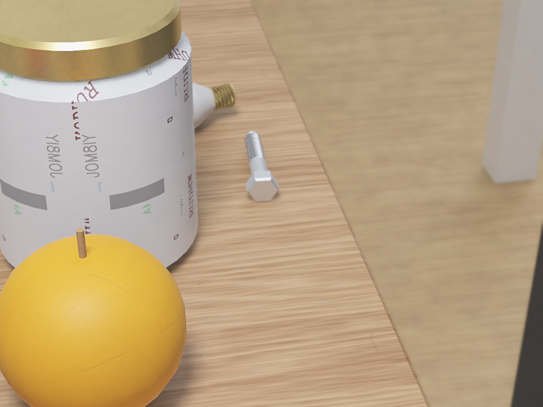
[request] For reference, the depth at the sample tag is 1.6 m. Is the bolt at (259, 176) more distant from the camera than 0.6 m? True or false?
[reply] false
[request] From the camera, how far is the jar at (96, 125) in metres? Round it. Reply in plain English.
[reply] Somewhere near 0.38 m.
